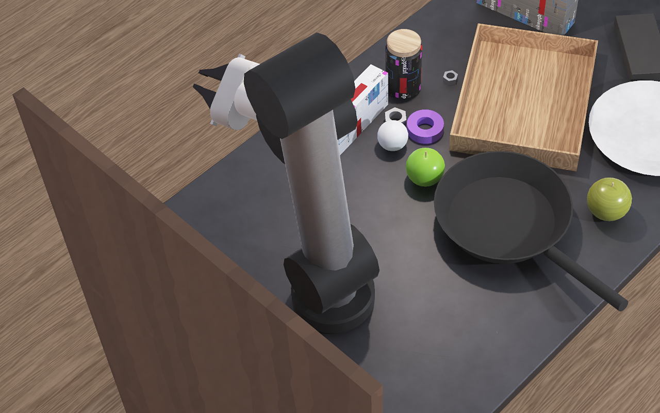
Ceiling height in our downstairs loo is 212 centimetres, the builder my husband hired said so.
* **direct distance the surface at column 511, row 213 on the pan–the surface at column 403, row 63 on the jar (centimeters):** 35
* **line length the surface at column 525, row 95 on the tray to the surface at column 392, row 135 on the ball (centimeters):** 29
